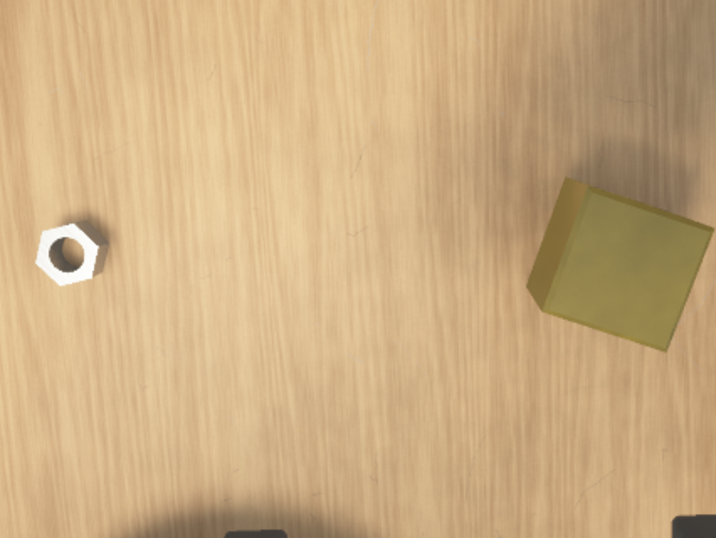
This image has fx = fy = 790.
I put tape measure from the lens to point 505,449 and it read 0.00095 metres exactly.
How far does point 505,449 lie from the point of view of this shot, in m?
I think there's been a mix-up: it looks like 0.24 metres, not 0.00095 metres.
